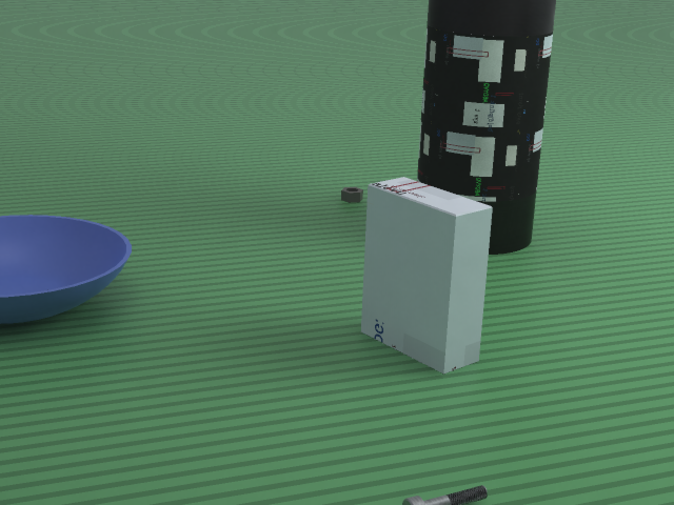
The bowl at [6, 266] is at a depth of 0.69 m.
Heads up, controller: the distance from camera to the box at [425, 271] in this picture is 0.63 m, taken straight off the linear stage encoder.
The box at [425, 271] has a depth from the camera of 0.63 m.
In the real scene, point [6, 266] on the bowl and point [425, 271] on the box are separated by 0.31 m, point to point.
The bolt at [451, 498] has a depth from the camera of 0.5 m.
